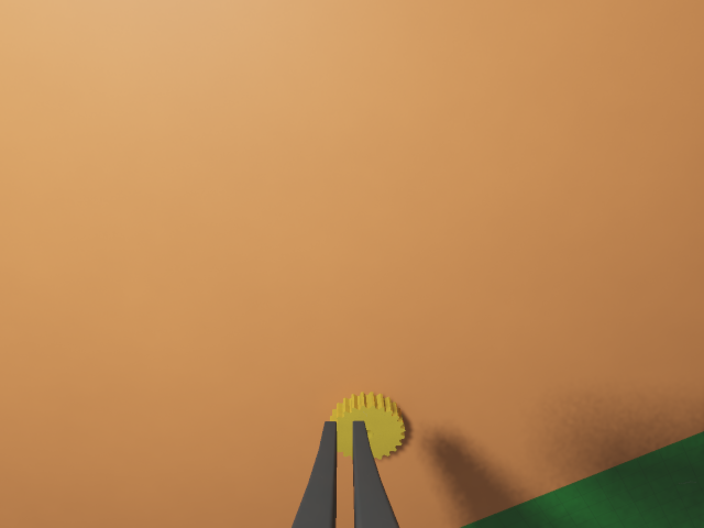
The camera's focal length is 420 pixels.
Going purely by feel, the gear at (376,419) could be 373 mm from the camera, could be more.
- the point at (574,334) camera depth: 216 mm.
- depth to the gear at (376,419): 222 mm.
